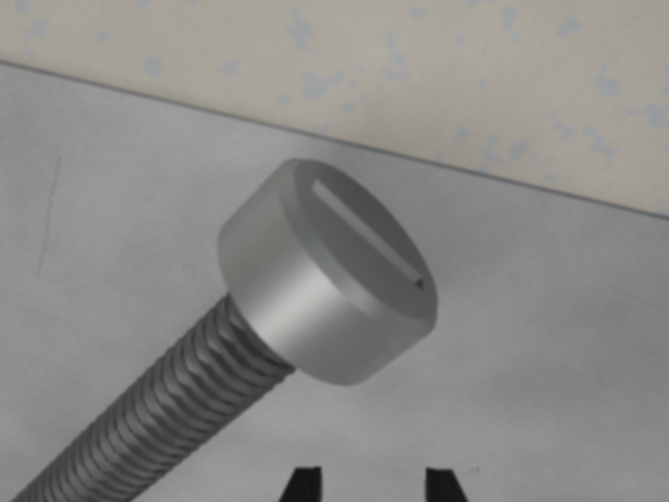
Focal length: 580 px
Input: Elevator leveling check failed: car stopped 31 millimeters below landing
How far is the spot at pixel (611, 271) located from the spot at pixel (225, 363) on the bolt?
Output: approx. 80 millimeters
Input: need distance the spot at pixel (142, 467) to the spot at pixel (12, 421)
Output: approx. 60 millimeters
